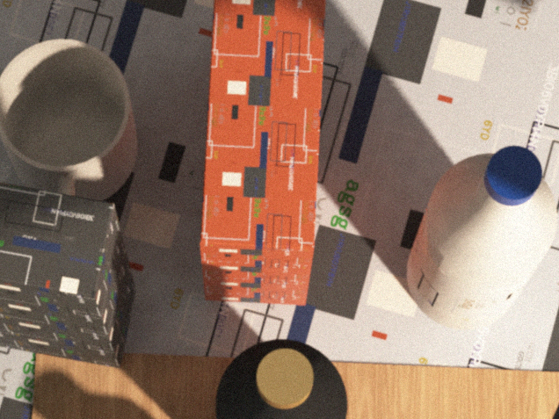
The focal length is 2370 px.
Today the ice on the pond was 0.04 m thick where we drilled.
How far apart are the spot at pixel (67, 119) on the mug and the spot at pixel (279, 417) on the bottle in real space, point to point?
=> Looks like 0.36 m.
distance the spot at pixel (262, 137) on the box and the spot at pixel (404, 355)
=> About 0.24 m, straight-line.
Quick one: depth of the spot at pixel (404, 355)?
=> 1.56 m.
